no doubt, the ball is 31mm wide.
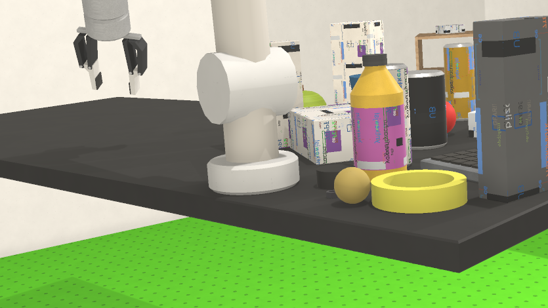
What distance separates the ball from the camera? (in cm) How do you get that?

Actual size = 3.1 cm (as stated)
Edges: (334, 185), (370, 185)
Size in pixels = 370 - 334 = 36 px
Focal length ≈ 810 px
Distance from the camera = focal length × actual size / size in pixels = 810 × 3.1 / 36 = 69.8 cm
